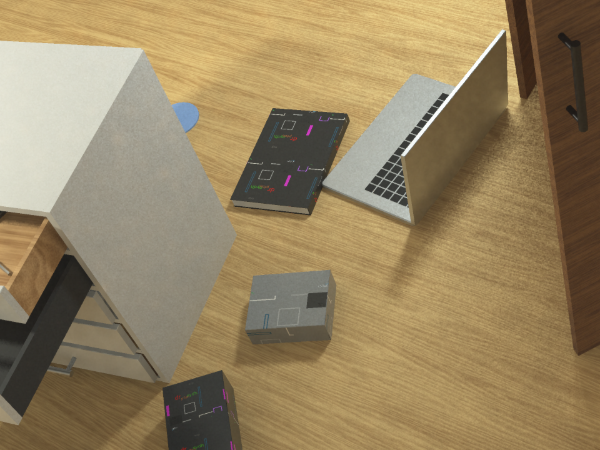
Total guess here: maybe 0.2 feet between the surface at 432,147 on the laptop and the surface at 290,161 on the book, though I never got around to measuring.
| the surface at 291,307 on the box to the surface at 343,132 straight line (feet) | 1.4 |
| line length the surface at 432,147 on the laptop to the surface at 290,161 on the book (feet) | 1.1 |
